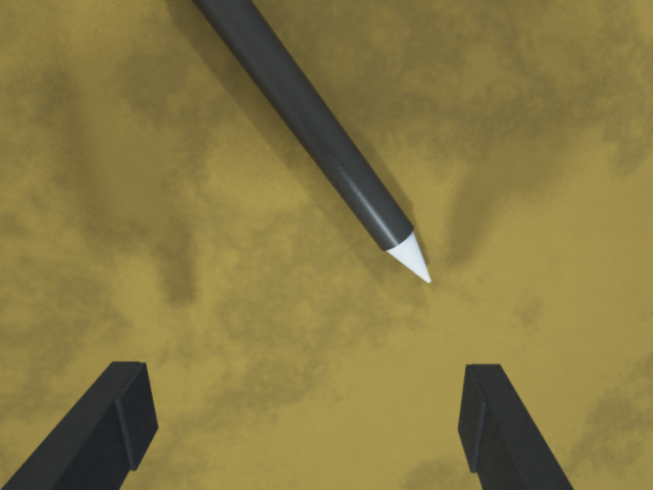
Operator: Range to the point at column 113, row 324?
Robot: About 15.6 centimeters.
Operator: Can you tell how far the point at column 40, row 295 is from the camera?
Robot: About 15.1 centimeters.
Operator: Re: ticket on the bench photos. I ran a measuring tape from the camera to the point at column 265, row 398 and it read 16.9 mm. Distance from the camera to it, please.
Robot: I think there's been a mix-up: it looks like 16.9 centimeters, not 16.9 mm.
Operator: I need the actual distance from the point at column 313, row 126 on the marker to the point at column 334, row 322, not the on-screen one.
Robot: About 7.2 centimeters.
